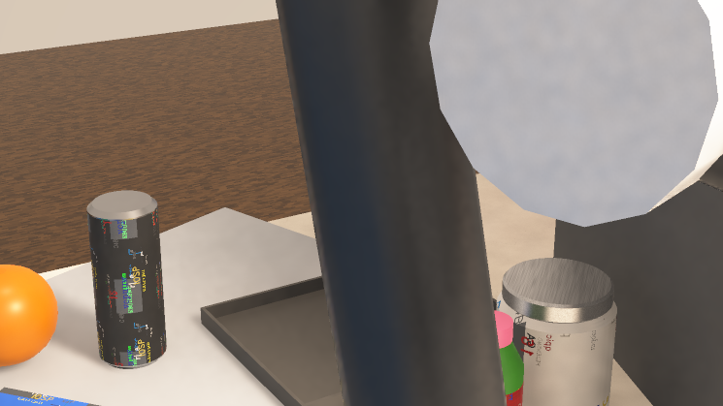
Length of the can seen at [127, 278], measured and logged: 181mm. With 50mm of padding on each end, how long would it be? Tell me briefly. It works out to 281mm.
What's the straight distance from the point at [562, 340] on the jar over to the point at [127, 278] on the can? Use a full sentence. The direct distance between the point at [562, 340] on the jar and the point at [127, 278] on the can works out to 429mm.
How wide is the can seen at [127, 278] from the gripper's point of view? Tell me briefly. The can seen at [127, 278] measures 66mm across.
